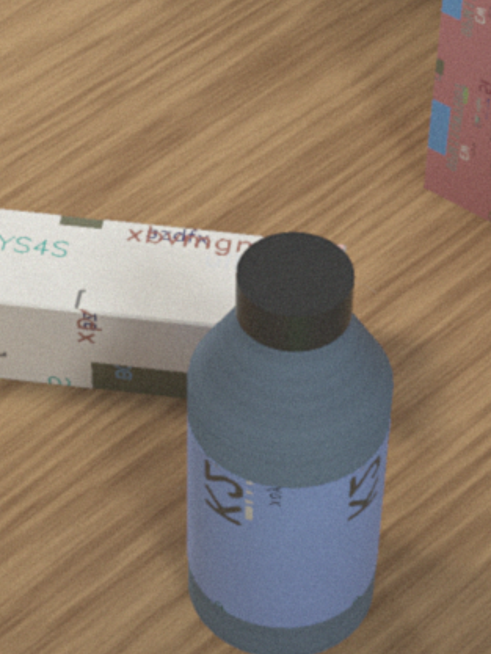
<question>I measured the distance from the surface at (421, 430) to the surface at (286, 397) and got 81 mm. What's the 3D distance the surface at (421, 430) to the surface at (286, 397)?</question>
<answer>81 mm.</answer>
